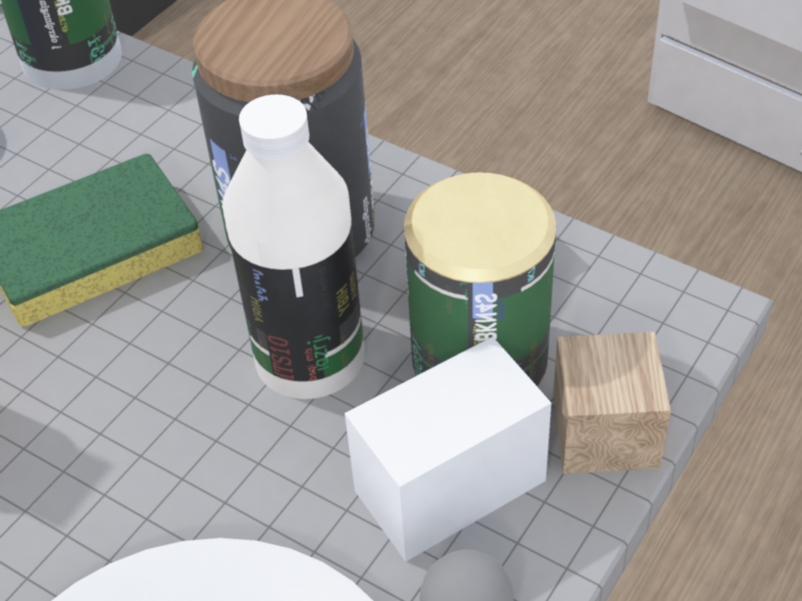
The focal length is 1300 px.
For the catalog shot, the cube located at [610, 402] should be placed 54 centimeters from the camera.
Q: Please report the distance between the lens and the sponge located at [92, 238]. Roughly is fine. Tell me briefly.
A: In camera coordinates, the sponge located at [92, 238] has a depth of 74 centimeters.
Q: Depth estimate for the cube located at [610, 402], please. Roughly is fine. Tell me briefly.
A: Measured from the camera, the cube located at [610, 402] is 63 centimeters away.
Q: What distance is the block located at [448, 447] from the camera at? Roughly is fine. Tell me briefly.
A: The depth of the block located at [448, 447] is 59 centimeters.
